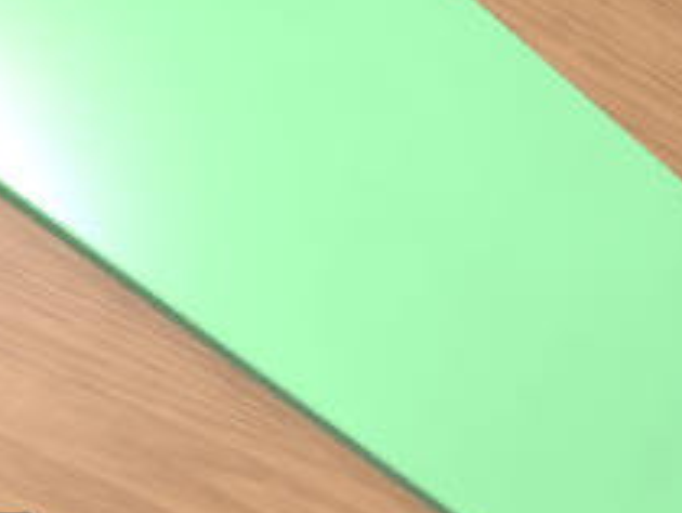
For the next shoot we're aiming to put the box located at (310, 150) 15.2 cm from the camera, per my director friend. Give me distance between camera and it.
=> 20.5 cm
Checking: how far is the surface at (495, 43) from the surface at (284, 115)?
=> 5.2 cm
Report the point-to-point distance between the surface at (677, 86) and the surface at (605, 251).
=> 7 cm
